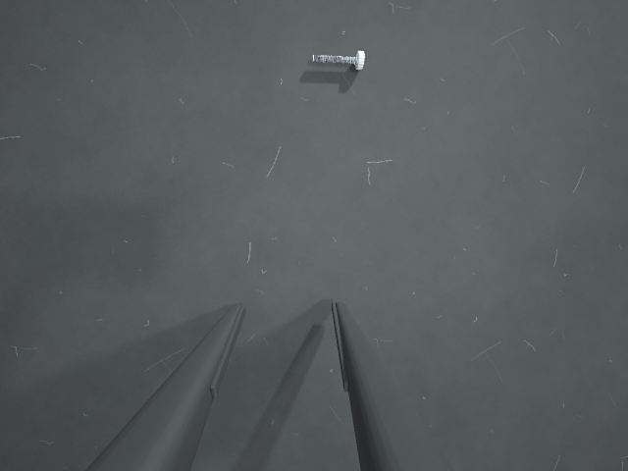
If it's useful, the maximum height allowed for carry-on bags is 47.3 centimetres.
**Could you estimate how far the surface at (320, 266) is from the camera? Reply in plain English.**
The surface at (320, 266) sits about 12.7 centimetres away.

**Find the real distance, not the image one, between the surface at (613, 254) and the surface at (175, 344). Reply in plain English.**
Looks like 24.2 centimetres.

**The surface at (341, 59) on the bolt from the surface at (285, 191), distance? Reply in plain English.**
My estimate is 6.6 centimetres.

